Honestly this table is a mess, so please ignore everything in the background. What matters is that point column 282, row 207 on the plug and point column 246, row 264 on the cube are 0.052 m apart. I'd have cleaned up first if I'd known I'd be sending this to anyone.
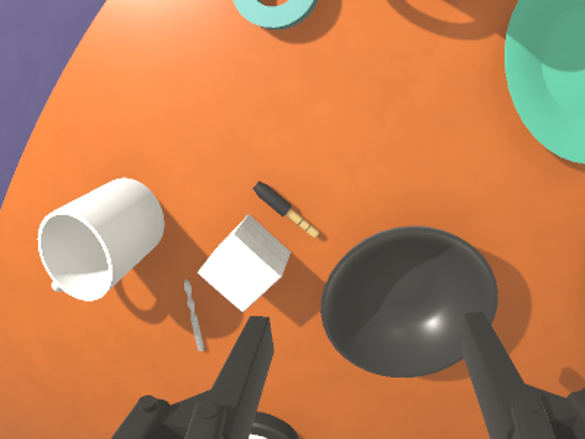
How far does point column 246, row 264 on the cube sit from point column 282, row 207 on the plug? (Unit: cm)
5.2 centimeters
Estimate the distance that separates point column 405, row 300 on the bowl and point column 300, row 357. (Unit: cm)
11.4 centimeters
